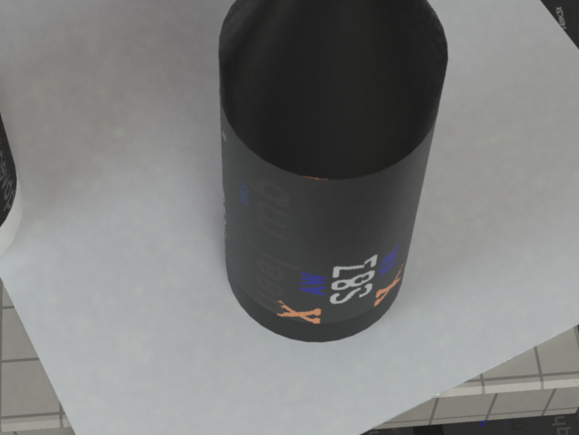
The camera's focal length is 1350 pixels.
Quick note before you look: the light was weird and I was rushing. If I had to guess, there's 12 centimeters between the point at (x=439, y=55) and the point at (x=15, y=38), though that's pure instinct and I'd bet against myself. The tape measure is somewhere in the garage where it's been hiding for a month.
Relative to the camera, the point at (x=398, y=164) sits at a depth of 36.8 centimeters.
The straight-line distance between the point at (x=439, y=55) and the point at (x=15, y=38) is 21.4 centimeters.
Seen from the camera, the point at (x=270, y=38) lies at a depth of 34.1 centimeters.
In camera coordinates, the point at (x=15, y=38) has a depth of 51.4 centimeters.
